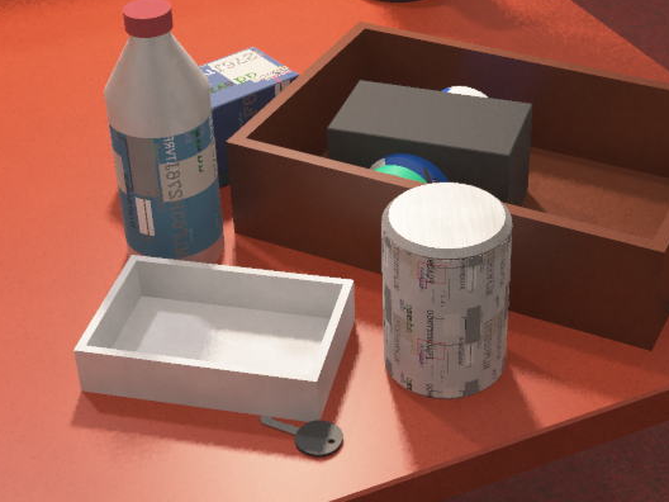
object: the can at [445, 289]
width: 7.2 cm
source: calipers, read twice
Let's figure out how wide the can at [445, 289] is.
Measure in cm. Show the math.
Actual size ≈ 7.2 cm (from the question)
There's nothing to calculate: the width is 7.2 cm.
